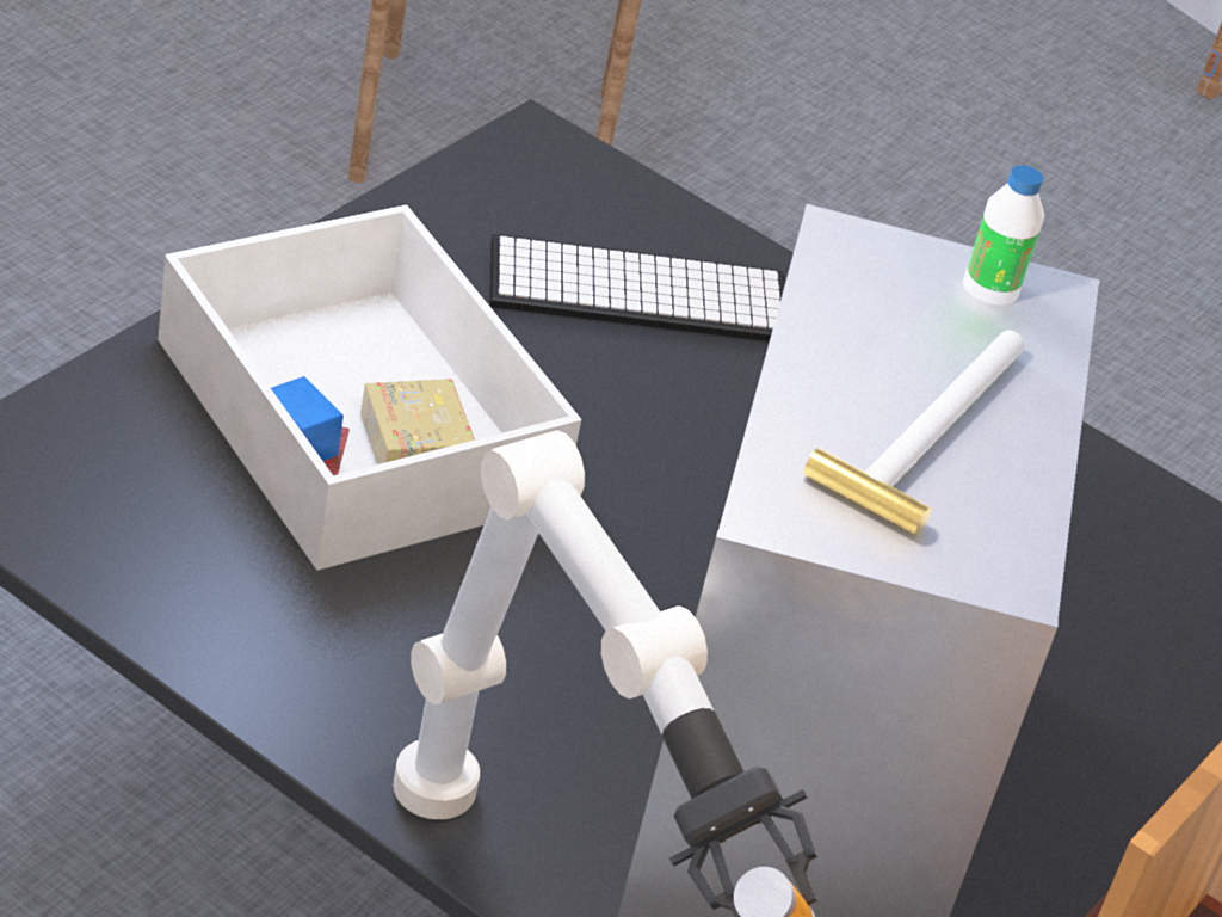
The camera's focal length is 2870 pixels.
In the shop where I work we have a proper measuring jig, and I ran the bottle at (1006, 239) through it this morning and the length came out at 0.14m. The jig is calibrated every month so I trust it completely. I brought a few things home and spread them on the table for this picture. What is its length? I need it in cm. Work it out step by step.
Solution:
True span = 14.0 cm (as stated)
No estimate is needed, so the answer is 14.0 cm.
